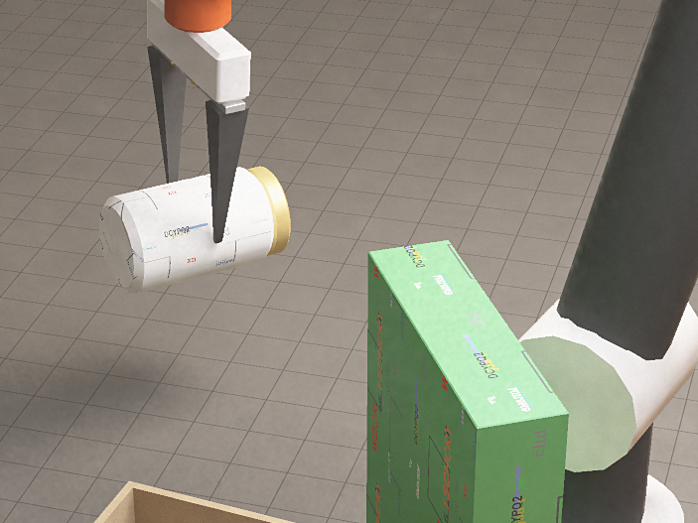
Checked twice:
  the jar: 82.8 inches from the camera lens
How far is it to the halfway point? 41.4 inches
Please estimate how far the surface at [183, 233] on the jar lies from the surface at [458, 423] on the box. 23.1 inches
